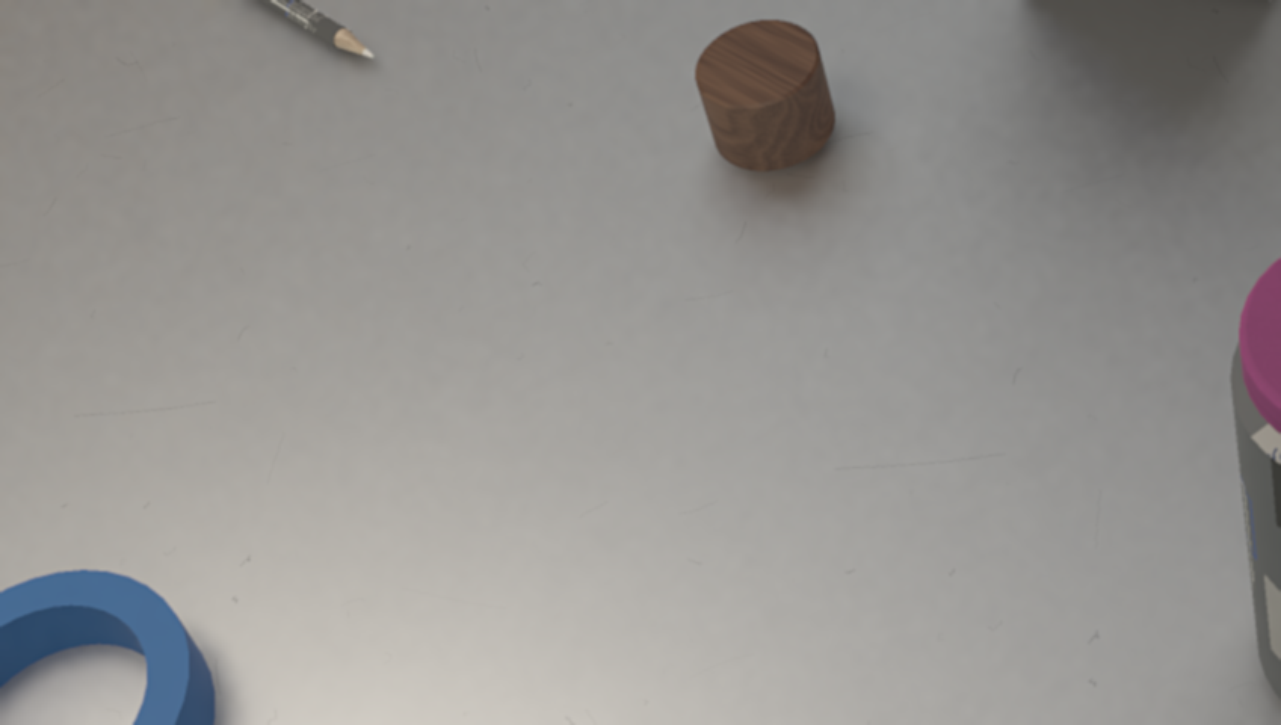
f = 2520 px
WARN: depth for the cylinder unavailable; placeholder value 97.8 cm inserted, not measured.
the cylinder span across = 4.5 cm
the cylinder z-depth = 91.5 cm
